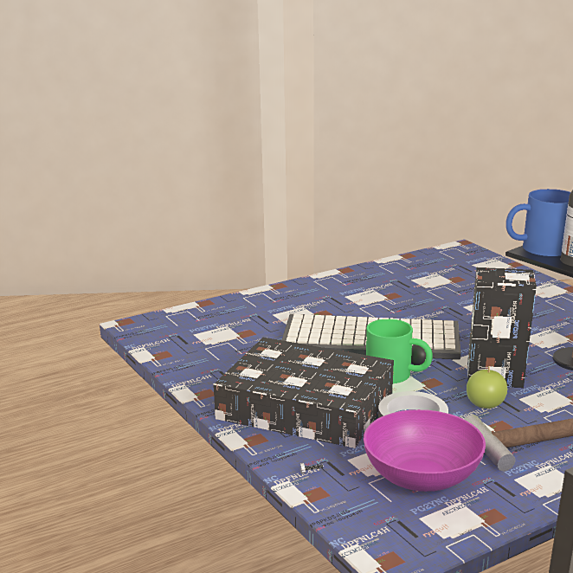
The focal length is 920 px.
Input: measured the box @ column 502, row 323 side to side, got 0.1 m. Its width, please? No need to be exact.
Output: 0.1 m
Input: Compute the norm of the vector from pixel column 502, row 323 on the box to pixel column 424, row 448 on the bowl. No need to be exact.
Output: 0.3 m
